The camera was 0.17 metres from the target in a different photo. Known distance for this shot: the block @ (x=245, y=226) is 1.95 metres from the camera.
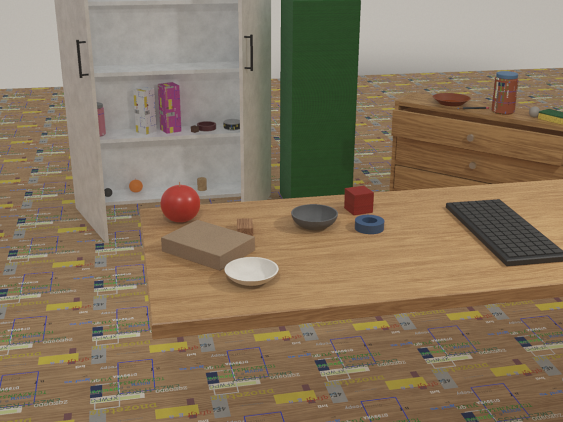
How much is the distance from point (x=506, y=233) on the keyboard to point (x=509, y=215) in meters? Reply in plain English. I get 0.13 metres.
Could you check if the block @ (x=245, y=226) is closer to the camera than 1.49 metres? Nope.
